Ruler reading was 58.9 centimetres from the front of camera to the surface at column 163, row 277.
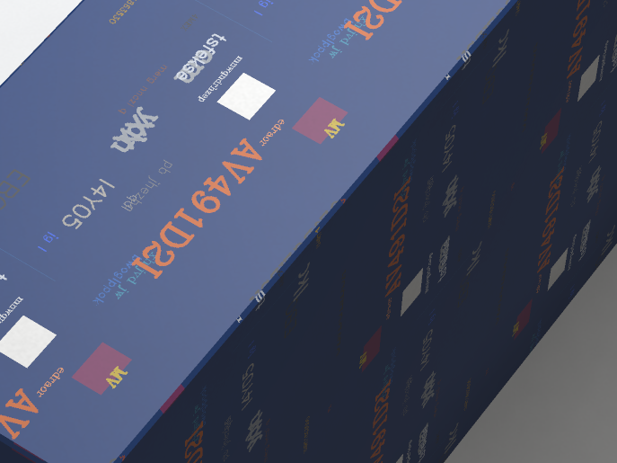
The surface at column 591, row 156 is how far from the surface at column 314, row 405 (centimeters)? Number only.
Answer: 11.5
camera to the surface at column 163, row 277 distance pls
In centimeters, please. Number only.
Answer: 58.9
